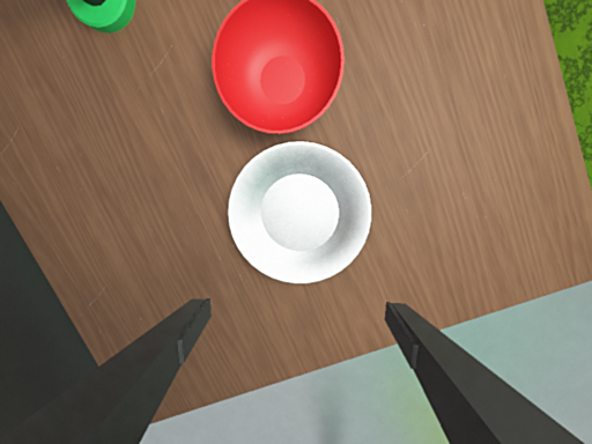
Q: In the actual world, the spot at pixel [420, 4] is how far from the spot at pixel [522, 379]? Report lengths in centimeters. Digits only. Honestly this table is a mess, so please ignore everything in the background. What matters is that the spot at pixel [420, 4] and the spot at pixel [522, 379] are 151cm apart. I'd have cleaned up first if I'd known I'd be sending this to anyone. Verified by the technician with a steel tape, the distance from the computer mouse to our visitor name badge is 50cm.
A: 151
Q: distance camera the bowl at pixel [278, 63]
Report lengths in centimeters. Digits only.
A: 37
